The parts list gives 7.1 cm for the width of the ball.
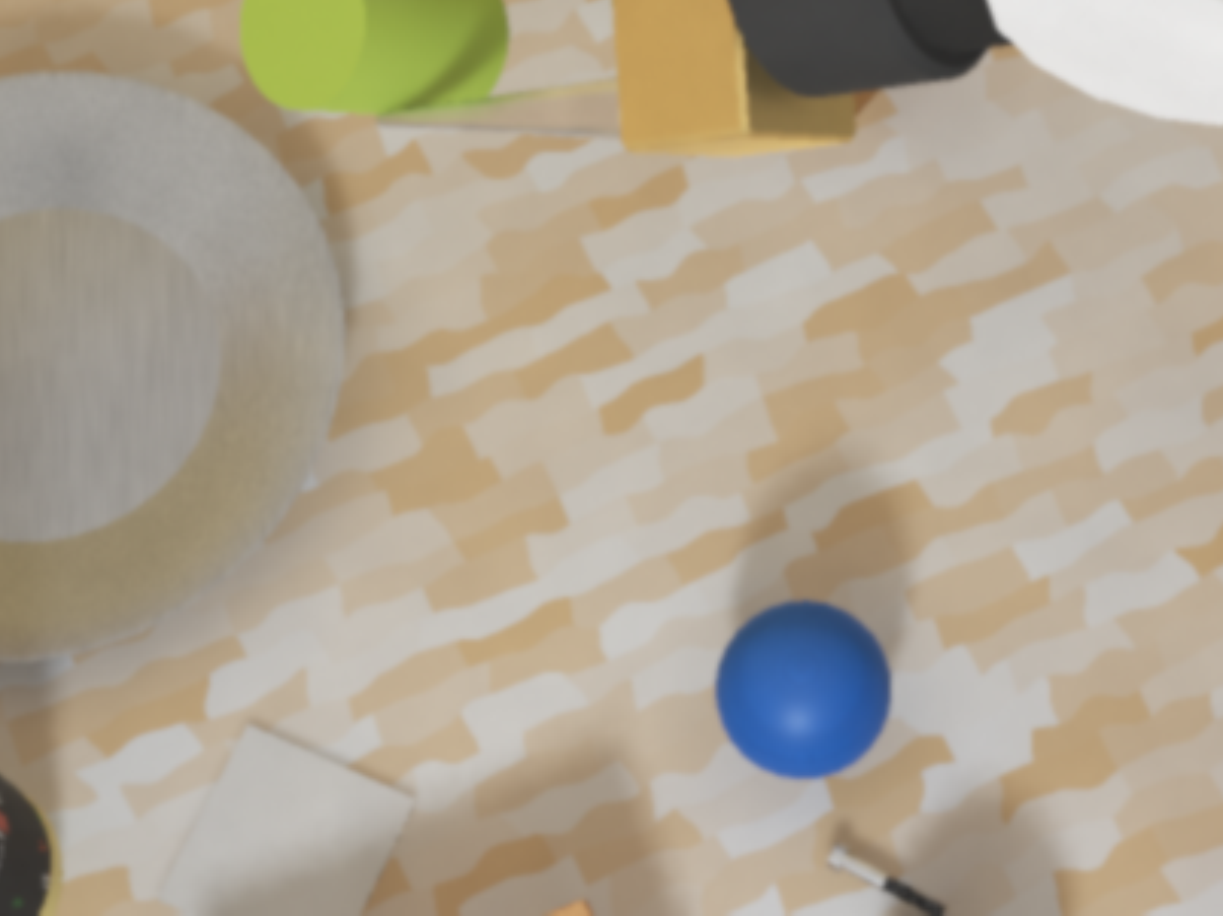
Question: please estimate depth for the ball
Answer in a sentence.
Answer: The distance from the camera to the ball is 123 cm.

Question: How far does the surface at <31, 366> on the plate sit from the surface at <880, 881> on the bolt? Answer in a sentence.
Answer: In the real scene, the surface at <880, 881> on the bolt and the surface at <31, 366> on the plate are separated by 44.1 cm, point to point.

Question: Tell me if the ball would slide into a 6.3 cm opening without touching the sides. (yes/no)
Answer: no

